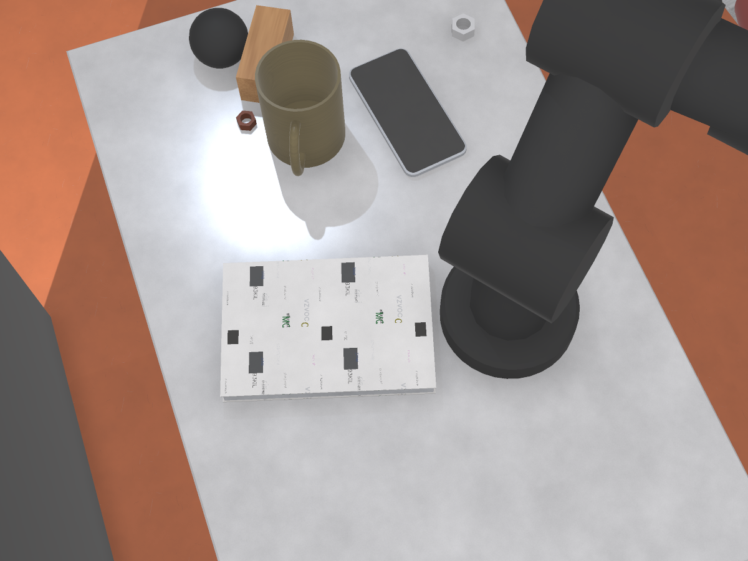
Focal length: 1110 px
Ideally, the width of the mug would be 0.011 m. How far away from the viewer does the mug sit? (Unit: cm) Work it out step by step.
True size: about 8.5 cm
Endpoints: (261, 114), (342, 98)
Size in pixels = sqrt((342 - 261)^2 + (114 - 98)^2) = 83 px
Depth = focal length * true size / size in pixels = 1110 * 8.5 / 83 = 113.7 cm
